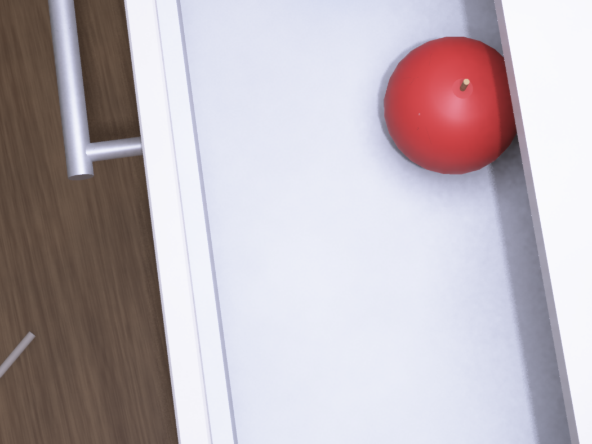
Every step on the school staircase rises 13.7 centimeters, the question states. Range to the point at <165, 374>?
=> roughly 86.7 centimeters
